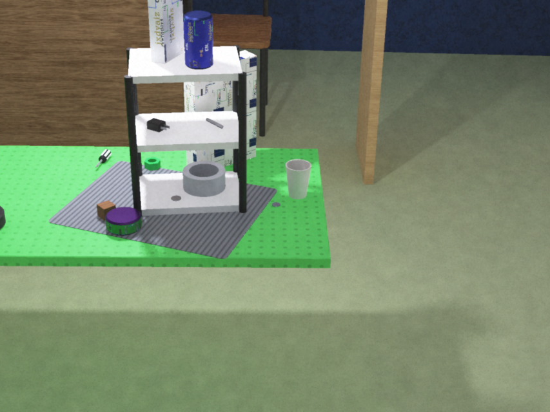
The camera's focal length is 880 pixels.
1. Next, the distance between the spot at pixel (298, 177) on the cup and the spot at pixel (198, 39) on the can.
0.45 meters.
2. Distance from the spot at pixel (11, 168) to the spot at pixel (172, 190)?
0.47 meters.
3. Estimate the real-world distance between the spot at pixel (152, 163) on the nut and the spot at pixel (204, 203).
0.26 meters.
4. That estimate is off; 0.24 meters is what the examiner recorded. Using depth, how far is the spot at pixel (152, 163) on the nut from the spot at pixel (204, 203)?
0.24 meters.
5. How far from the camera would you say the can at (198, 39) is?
1.82 meters.
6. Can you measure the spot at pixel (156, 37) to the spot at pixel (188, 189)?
0.37 meters.
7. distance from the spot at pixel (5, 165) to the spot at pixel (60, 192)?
0.22 meters.
